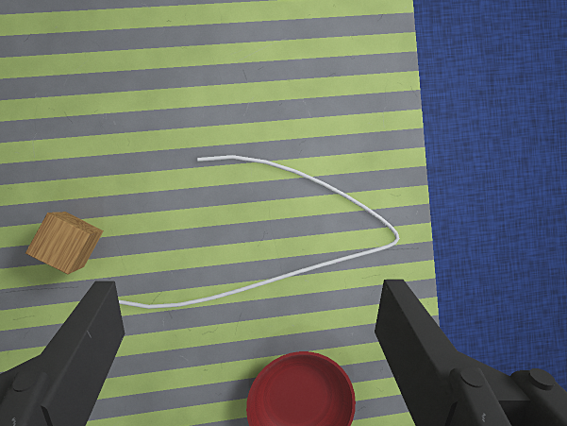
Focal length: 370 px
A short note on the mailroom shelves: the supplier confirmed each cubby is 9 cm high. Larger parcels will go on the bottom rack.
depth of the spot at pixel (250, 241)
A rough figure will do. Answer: About 37 cm from the camera.
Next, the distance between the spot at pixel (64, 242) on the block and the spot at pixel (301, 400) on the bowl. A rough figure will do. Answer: I get 27 cm.
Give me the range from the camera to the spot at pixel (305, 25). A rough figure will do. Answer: Somewhere near 37 cm.
